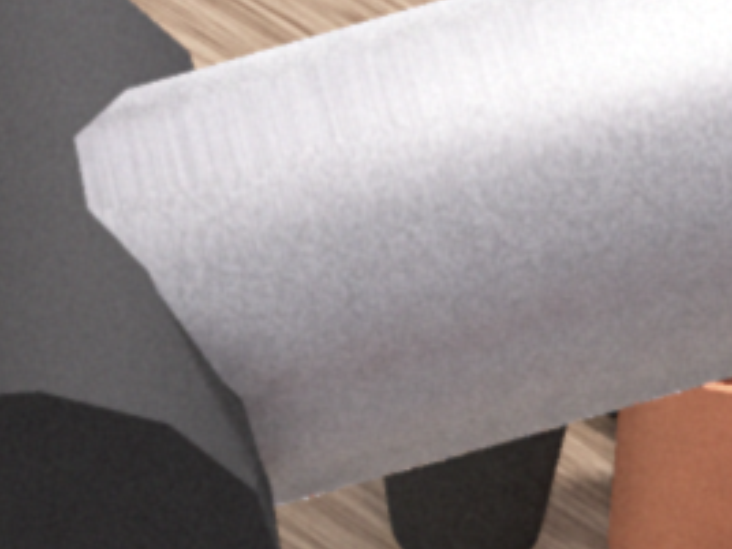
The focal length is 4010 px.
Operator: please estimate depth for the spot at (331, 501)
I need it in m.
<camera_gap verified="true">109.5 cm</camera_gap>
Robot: 1.095 metres.
